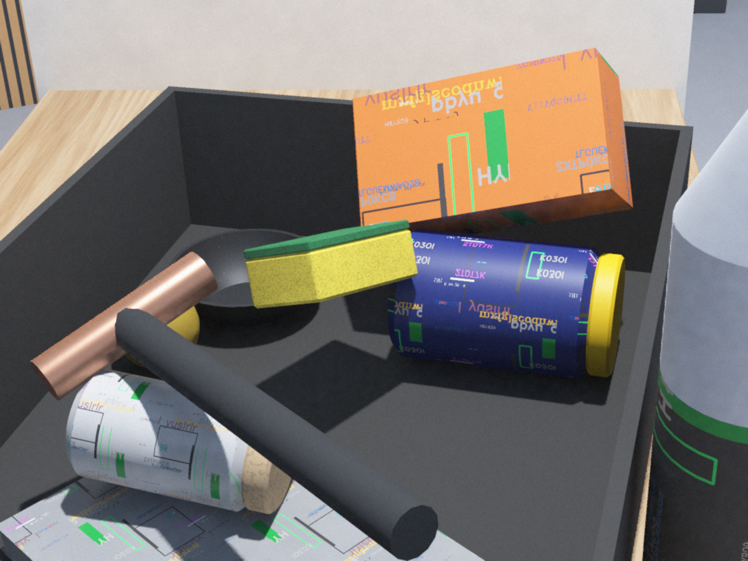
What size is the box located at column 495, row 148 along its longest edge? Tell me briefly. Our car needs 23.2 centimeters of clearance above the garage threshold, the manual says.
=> My estimate is 17.8 centimeters.
